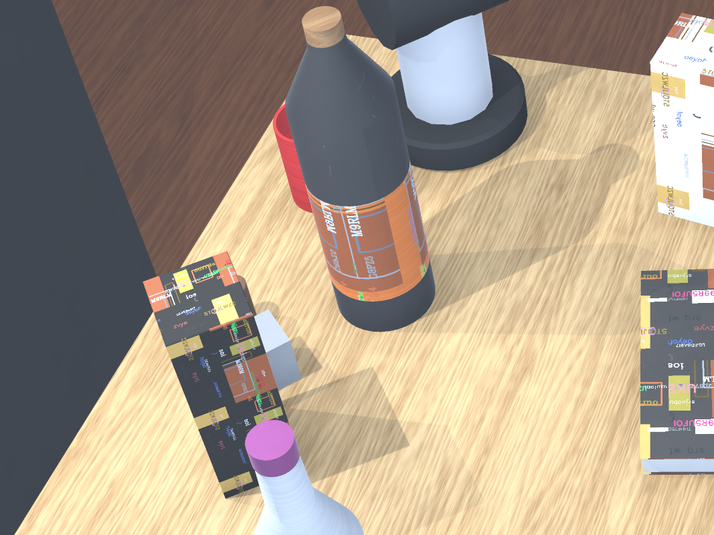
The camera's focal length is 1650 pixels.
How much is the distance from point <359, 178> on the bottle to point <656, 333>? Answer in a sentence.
My estimate is 27.9 centimetres.

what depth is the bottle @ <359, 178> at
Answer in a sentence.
It's about 130.1 centimetres away.

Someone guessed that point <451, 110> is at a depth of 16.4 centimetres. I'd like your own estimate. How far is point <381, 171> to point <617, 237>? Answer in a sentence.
The distance is about 26.8 centimetres.

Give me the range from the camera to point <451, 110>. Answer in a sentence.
It's about 153.6 centimetres away.

